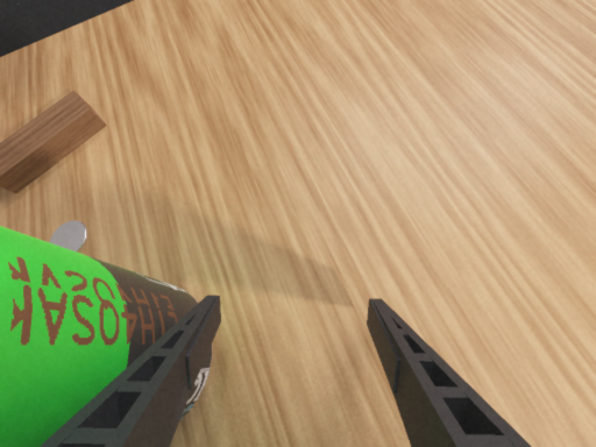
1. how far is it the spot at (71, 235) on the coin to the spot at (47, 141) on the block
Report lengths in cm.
6.4 centimeters
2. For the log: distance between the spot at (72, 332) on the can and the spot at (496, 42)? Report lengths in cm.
24.1 centimeters
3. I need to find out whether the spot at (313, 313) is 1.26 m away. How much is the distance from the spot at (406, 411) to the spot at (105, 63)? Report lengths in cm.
28.5 centimeters
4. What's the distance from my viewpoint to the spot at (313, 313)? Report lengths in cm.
13.6 centimeters
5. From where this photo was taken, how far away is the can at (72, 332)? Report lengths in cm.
6.6 centimeters
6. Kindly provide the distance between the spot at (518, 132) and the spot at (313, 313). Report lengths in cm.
14 centimeters
